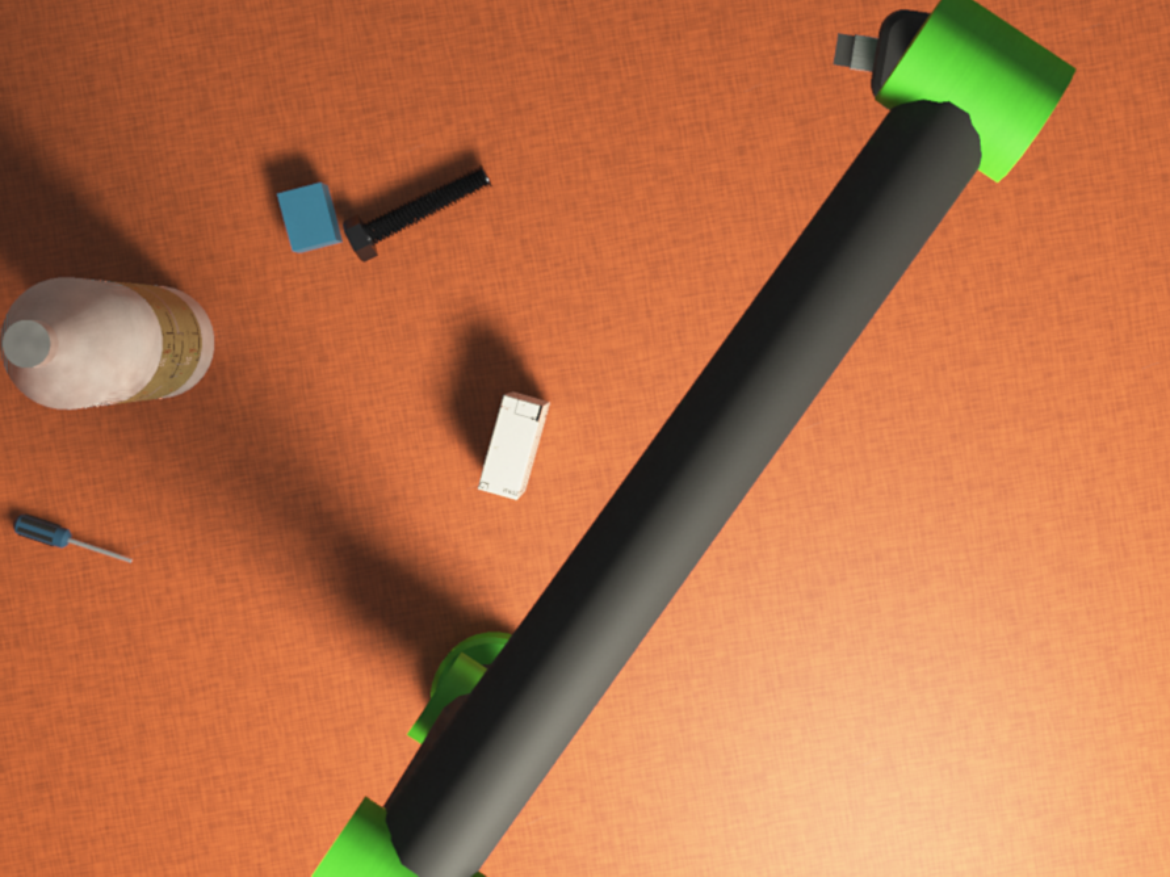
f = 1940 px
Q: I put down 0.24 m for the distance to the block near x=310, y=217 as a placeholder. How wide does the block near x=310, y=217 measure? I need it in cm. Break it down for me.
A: Depth ≈ 149.4 cm
Edges: (285, 224), (334, 211)
Size in pixels = √((334 − 285)² + (224 − 211)²) = 51 px
Real size = depth × size in pixels ÷ focal length = 149.4 × 51 ÷ 1940 = 3.9 cm
